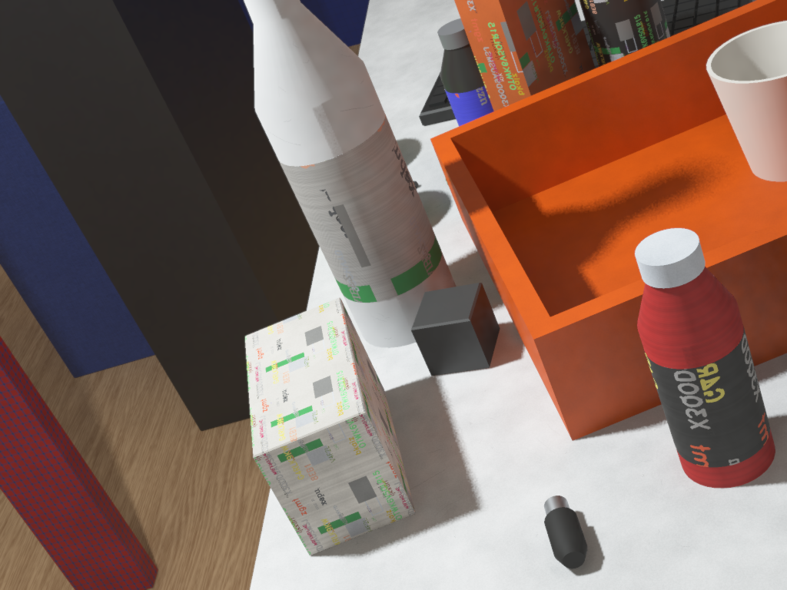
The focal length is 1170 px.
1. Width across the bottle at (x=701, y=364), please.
47 mm
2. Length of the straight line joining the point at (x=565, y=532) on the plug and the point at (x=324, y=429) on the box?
138 mm
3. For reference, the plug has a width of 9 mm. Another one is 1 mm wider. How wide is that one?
10 mm
